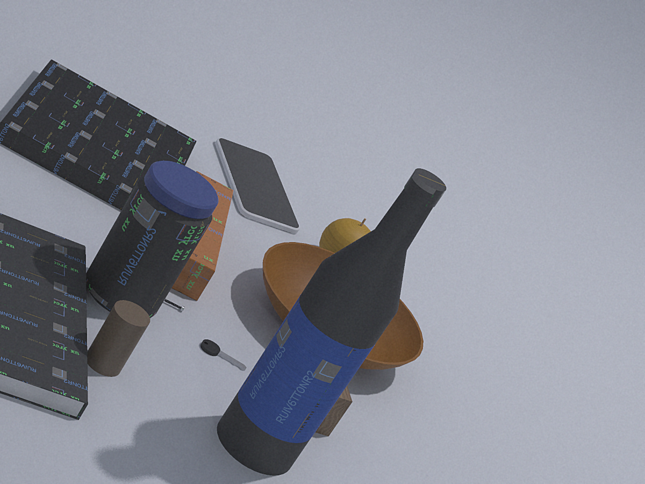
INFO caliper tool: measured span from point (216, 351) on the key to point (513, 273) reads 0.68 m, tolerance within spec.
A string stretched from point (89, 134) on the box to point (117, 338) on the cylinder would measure 0.41 m.
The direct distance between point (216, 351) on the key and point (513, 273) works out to 0.68 m.
